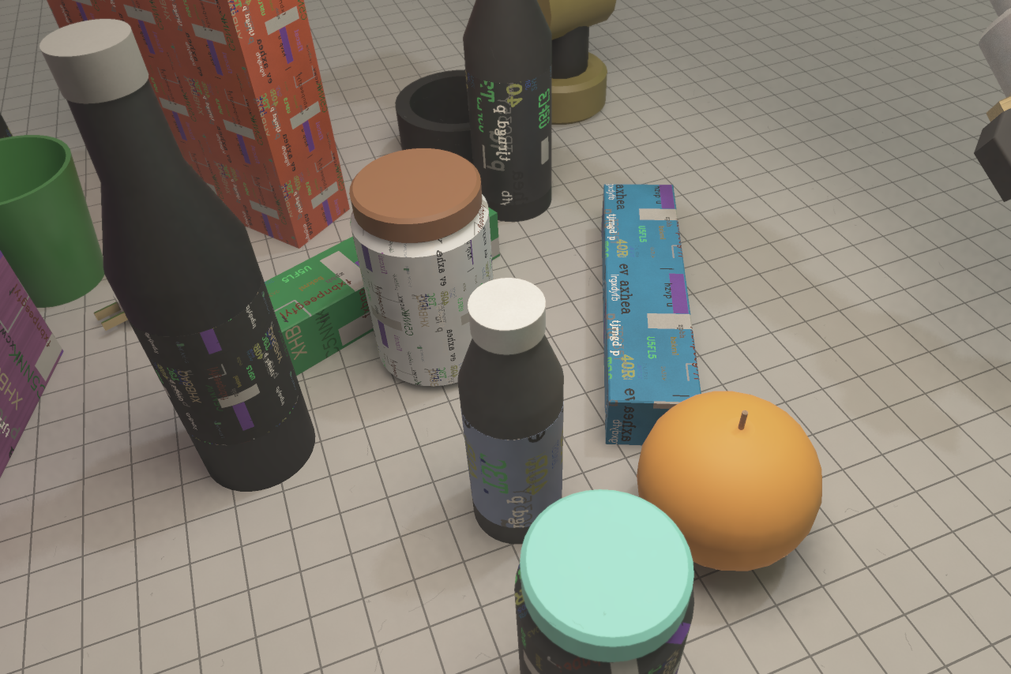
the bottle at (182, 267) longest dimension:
23 cm
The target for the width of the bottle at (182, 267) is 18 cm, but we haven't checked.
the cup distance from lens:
48 cm
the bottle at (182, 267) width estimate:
6 cm
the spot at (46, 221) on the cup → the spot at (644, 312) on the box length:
37 cm
